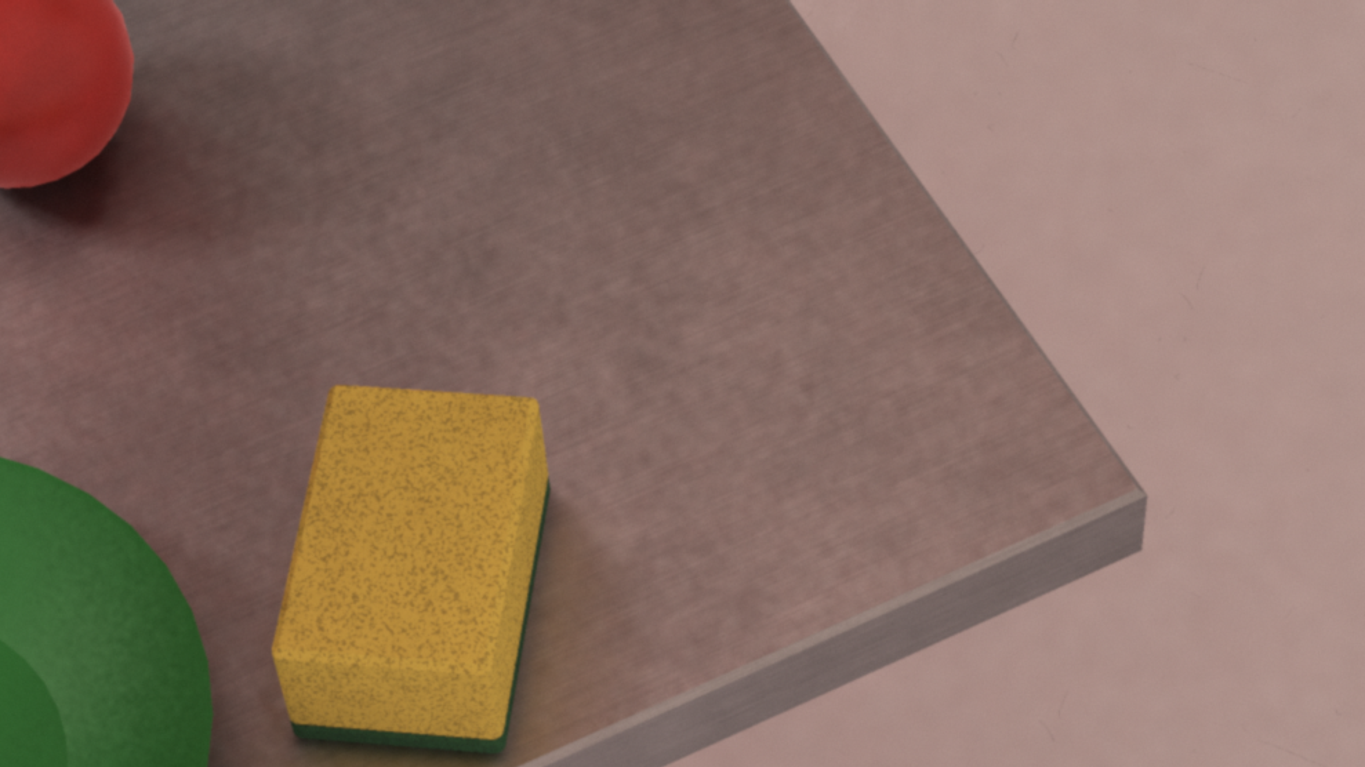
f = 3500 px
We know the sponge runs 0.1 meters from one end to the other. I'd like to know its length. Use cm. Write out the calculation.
Real size = 10.0 cm (as stated)
There's nothing to calculate: the length is 10.0 cm.
